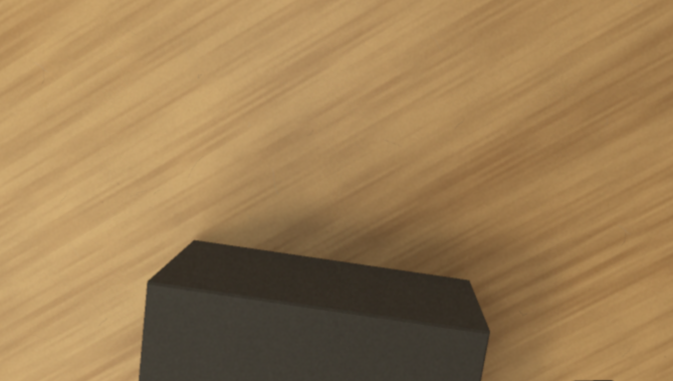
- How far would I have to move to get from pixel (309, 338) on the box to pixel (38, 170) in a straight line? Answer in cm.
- 14 centimeters
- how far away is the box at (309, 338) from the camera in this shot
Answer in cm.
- 21.7 centimeters
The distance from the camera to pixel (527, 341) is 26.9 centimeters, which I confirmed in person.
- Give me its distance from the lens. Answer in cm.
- 26.9 centimeters
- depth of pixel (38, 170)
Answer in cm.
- 27.1 centimeters
